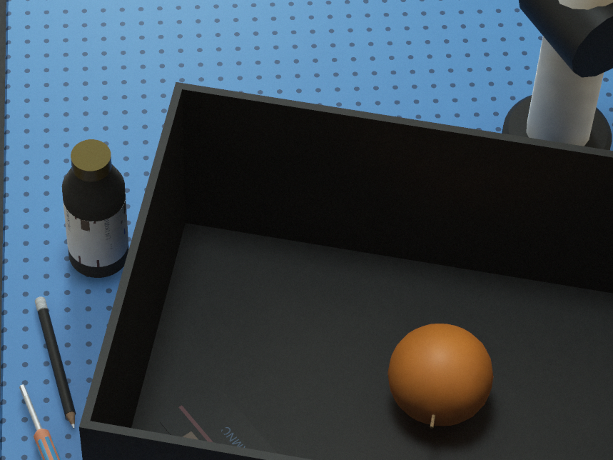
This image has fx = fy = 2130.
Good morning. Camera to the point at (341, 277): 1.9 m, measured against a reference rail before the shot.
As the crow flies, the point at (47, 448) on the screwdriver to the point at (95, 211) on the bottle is 0.21 m.
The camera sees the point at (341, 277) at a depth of 1.9 m.
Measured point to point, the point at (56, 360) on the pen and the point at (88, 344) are 0.04 m apart.
